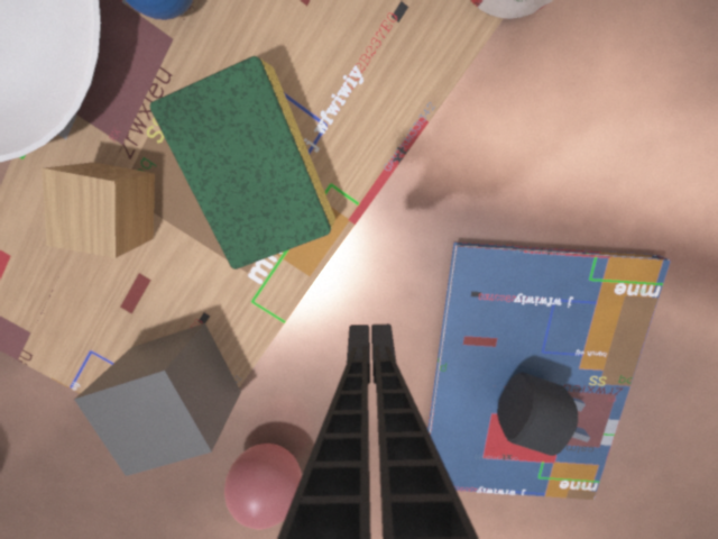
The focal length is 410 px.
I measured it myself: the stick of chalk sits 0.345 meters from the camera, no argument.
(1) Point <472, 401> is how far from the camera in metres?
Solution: 0.299 meters
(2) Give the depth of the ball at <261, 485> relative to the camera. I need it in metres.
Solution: 0.283 meters
